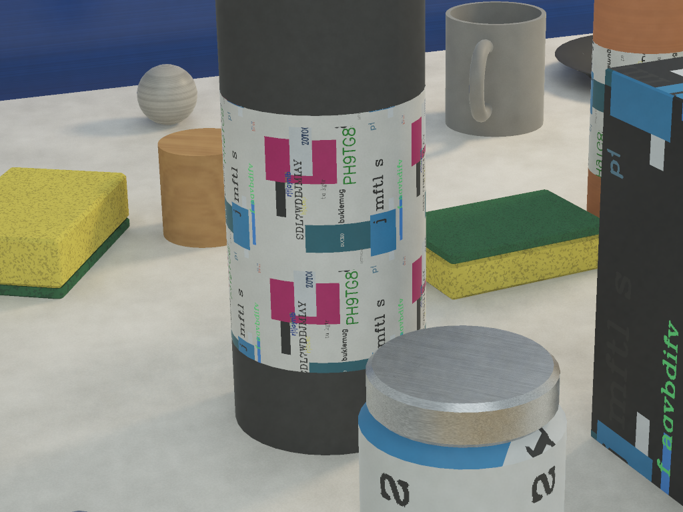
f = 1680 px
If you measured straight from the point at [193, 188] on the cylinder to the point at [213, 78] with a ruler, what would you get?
0.364 meters
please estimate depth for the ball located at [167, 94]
1.167 meters
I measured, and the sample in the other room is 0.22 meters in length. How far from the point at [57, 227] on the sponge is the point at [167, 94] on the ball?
0.28 meters
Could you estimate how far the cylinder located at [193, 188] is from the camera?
0.956 meters
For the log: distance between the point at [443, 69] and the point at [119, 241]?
0.419 meters
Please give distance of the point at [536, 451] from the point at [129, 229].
0.524 meters
